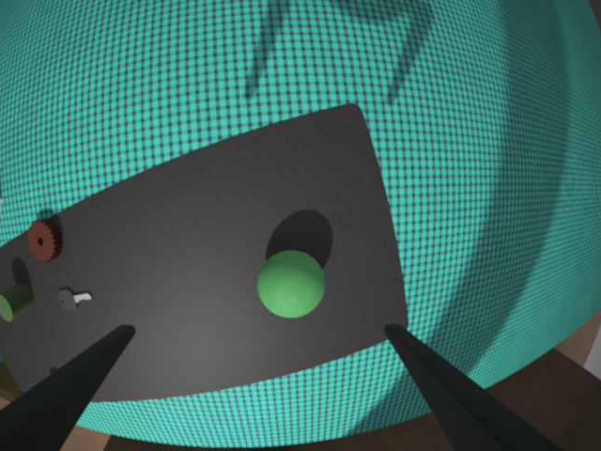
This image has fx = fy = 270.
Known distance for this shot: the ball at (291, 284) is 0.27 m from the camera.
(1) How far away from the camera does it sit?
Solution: 0.27 m
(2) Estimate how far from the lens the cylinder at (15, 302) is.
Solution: 0.24 m
